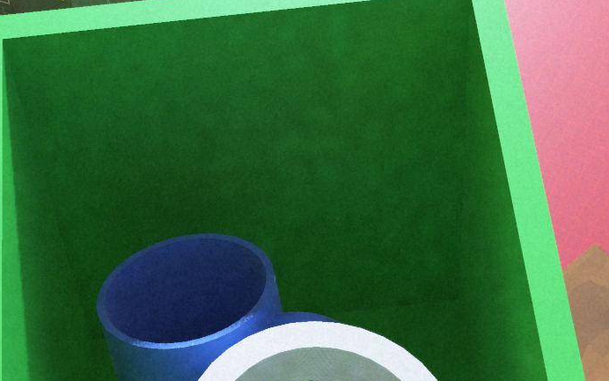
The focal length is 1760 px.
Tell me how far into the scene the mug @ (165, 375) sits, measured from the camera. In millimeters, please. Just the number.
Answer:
641
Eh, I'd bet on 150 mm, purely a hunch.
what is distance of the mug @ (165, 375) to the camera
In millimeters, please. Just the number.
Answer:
641
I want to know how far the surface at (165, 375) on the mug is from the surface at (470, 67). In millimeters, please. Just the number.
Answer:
171
